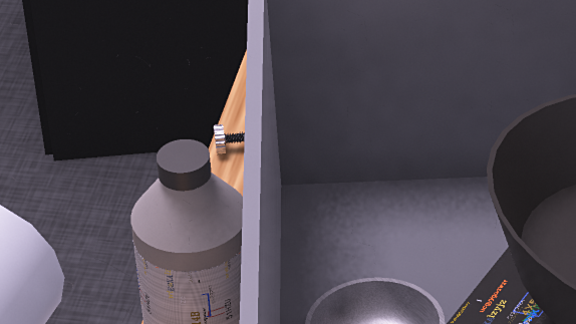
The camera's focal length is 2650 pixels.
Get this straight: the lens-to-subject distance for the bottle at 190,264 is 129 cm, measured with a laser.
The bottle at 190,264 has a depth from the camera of 129 cm.
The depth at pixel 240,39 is 230 cm.
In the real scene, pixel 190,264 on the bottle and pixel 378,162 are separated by 19 cm, point to point.
